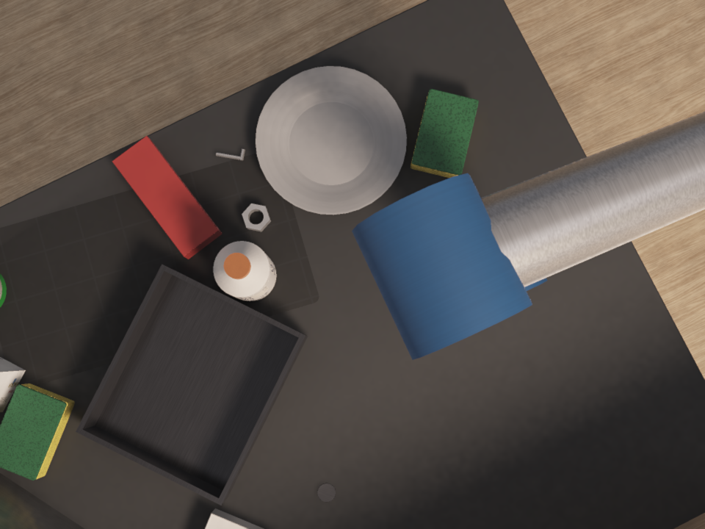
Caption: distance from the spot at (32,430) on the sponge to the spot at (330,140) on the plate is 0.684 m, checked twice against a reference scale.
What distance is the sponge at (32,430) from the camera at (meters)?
1.458
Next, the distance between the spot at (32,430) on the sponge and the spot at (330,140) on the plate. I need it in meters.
0.684
